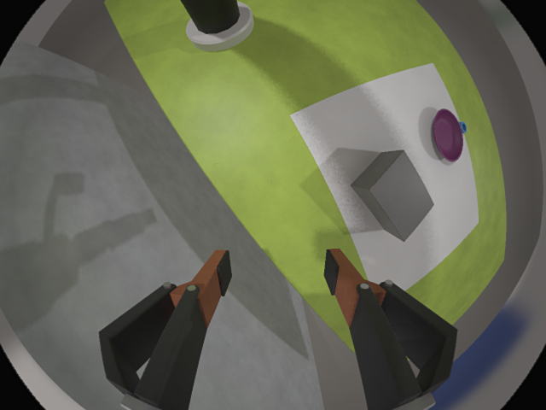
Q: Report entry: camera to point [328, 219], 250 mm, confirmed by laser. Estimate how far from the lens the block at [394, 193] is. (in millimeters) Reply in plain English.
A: 188 mm from the camera.
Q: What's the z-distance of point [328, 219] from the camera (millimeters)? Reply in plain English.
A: It's 250 mm away.
